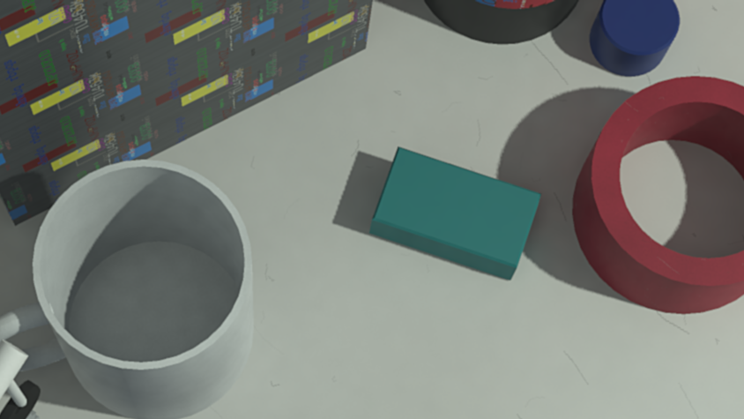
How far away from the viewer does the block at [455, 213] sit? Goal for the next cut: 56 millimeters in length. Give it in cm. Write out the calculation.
Physical span: about 7.1 cm
Endpoints: (382, 189), (526, 237)
Span in pixels = sqrt((526 - 382)^2 + (237 - 189)^2) = 152 px
Focal length: about 1610 px
Distance = focal length * physical span / span in pixels = 1610 * 7.1 / 152 = 75.2 cm
